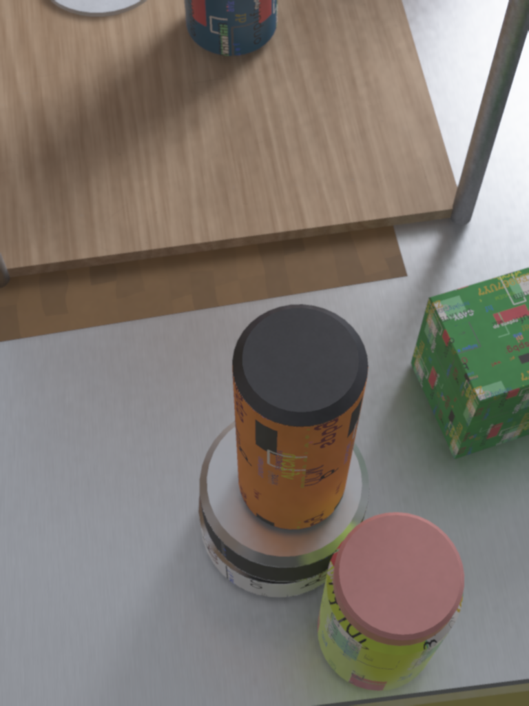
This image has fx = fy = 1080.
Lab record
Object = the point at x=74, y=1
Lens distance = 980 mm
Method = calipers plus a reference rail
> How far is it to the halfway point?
Going by the figure you gave, it's 490 mm.
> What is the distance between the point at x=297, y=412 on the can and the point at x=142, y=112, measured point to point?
I get 483 mm.
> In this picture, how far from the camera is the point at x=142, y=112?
928 mm from the camera.
